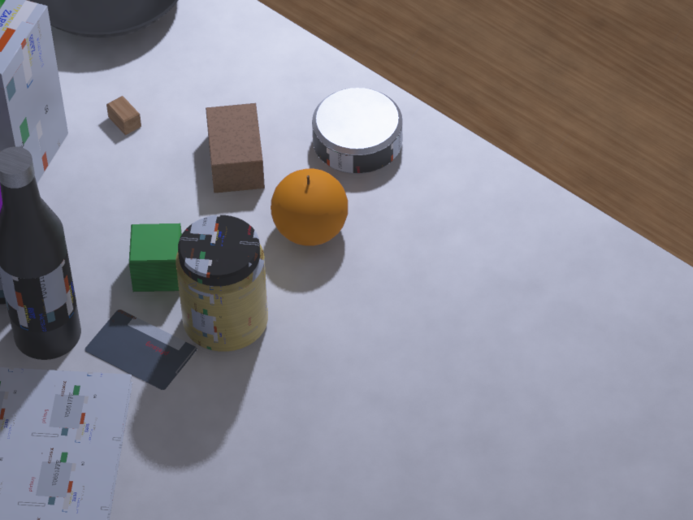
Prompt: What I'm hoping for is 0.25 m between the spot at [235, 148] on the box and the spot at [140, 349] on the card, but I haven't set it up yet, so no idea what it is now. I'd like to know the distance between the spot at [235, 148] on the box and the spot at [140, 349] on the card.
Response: 0.22 m

